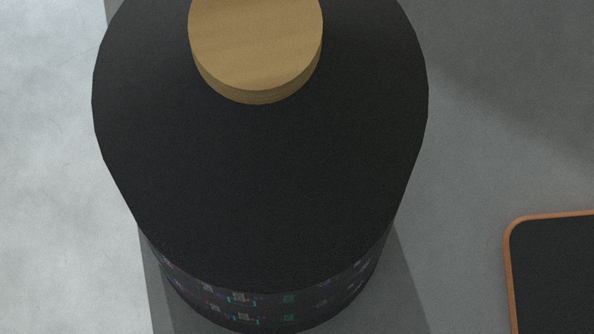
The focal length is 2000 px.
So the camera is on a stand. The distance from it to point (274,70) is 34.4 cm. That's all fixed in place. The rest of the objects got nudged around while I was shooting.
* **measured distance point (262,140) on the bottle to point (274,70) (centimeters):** 2.7
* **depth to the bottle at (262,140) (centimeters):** 36.9
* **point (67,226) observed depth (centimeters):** 117.4
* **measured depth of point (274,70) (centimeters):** 34.4
